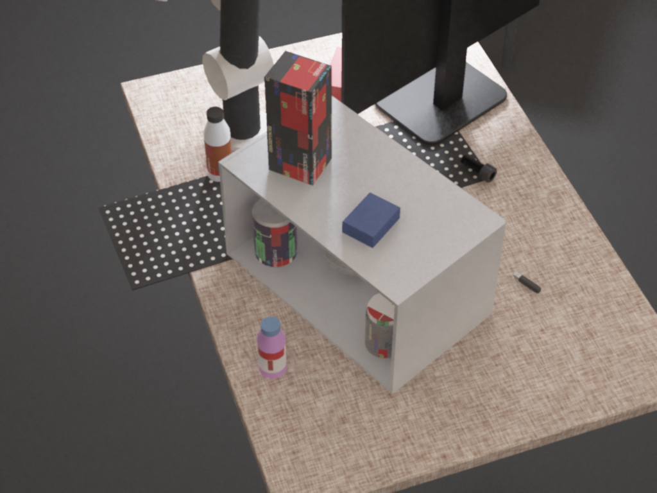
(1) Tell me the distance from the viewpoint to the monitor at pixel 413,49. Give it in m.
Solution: 2.32 m.
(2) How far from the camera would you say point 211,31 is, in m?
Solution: Point 211,31 sits about 3.67 m away.
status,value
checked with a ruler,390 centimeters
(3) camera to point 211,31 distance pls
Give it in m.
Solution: Depth: 3.9 m.
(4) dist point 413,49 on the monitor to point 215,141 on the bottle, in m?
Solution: 0.42 m
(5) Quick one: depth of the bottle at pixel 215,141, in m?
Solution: Depth: 2.42 m.
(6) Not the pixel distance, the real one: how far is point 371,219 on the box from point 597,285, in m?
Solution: It comes to 0.5 m.
